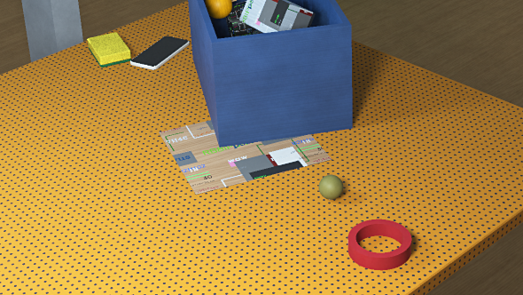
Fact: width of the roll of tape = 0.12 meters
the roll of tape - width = 0.12 meters
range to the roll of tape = 2.02 meters
